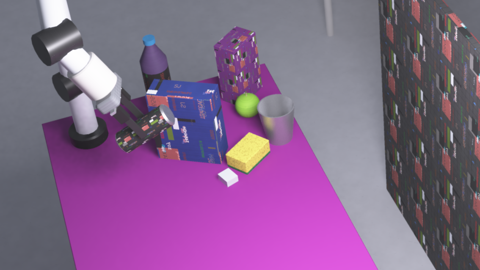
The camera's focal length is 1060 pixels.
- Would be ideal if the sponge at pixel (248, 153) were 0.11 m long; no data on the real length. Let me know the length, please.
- About 0.1 m.
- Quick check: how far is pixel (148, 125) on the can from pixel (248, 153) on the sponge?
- I'd say 0.28 m.
